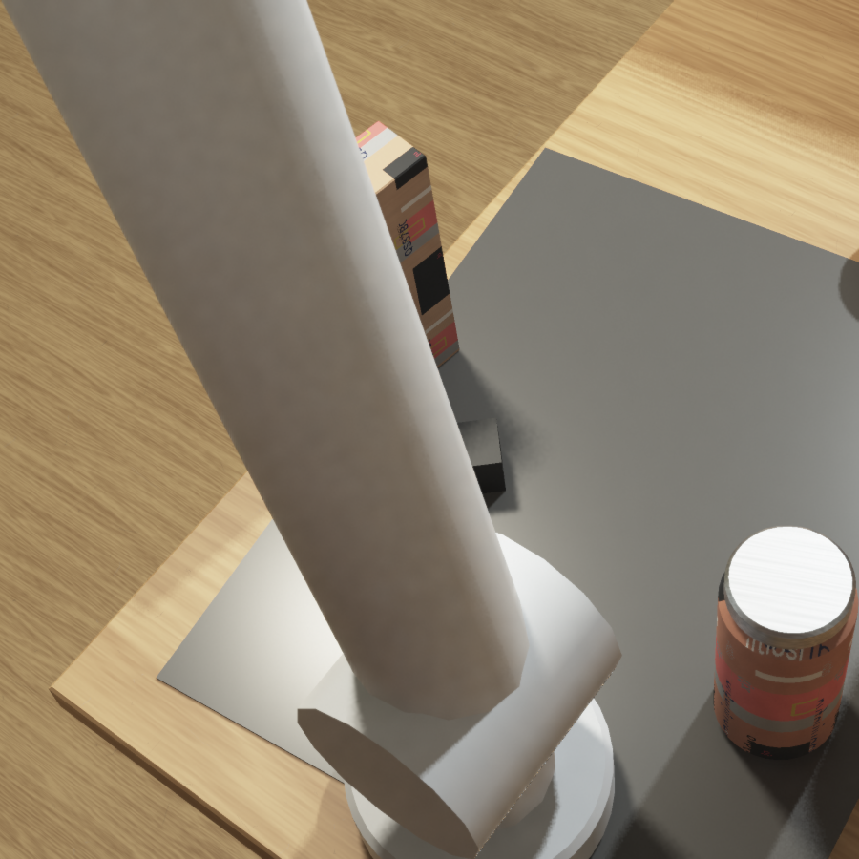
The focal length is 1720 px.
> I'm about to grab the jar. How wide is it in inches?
2.5 inches
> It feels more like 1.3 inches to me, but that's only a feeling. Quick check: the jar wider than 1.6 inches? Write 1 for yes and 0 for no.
1
